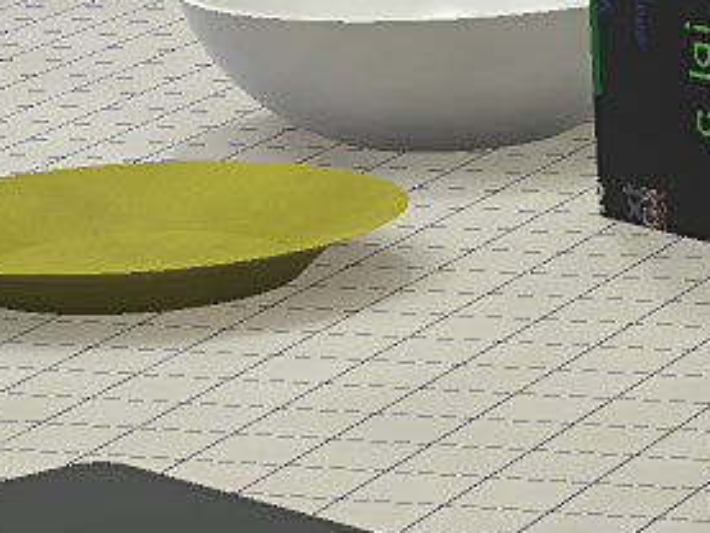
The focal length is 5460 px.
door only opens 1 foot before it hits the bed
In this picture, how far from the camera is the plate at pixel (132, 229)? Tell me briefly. It's about 4.7 feet away.
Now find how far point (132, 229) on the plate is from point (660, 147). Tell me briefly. Estimated: 0.5 feet.
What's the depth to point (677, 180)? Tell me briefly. That's 4.6 feet.
